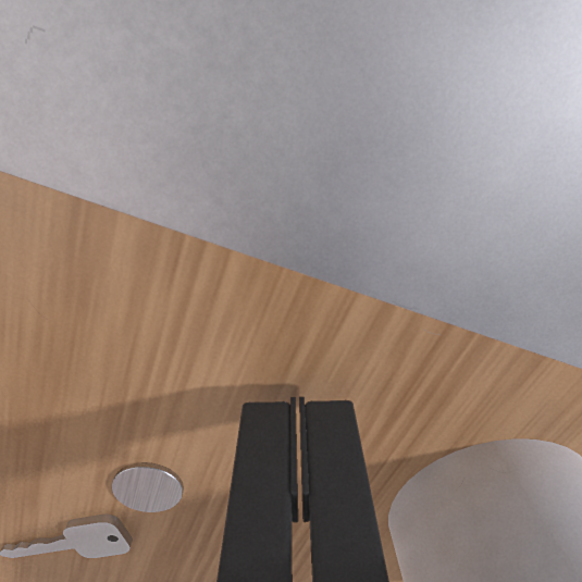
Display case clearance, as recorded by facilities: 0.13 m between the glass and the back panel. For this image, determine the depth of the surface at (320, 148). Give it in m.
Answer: Along the camera's viewing axis, the surface at (320, 148) is 0.078 m out.
